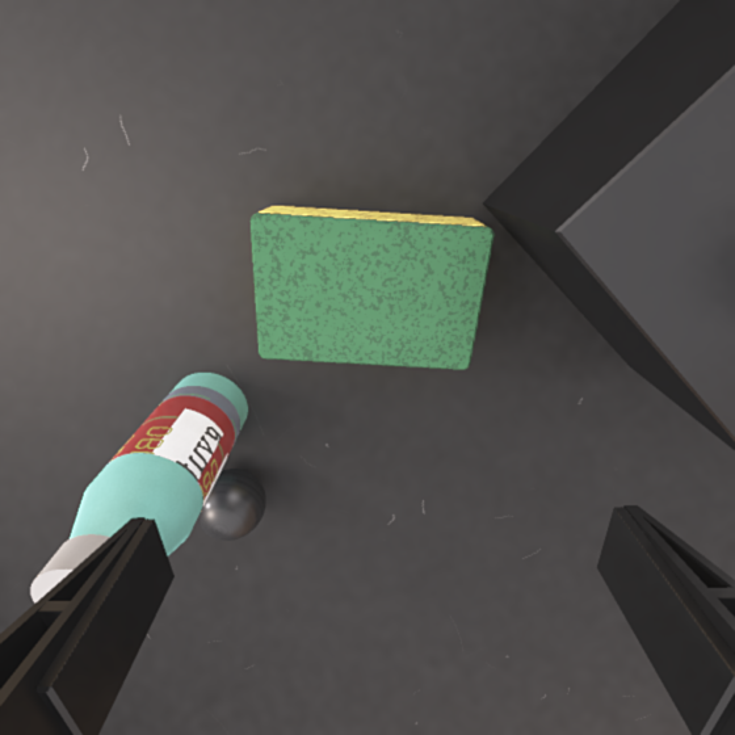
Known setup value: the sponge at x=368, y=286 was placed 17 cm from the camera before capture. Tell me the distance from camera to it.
17 cm
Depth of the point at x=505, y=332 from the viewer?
roughly 21.4 cm
